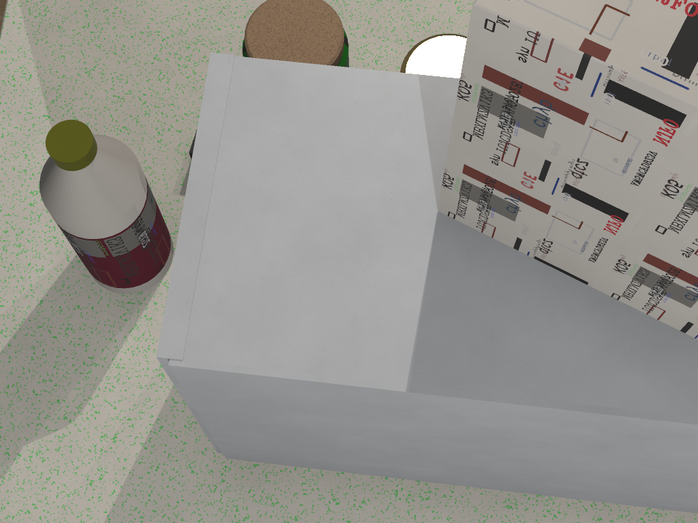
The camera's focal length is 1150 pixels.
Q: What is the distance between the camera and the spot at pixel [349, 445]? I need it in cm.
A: 75.7 centimeters.
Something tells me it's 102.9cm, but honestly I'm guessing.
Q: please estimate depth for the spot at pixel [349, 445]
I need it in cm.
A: 75.7 centimeters.
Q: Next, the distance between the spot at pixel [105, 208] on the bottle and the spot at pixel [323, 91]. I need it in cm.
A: 19.4 centimeters.
